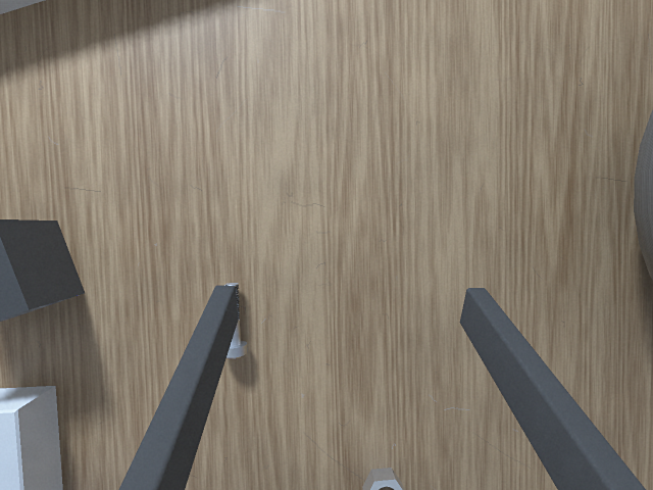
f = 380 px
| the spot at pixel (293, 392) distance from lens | 6.7 inches |
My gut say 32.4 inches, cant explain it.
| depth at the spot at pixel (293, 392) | 6.7 inches |
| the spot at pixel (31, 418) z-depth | 5.9 inches |
